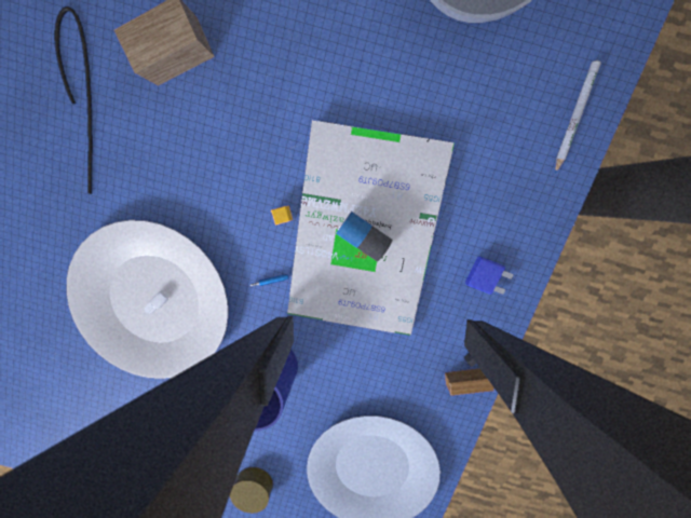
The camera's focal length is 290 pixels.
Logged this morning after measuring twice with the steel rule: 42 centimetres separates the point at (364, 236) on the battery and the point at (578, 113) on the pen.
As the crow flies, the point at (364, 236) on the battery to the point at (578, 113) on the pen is 42 centimetres.
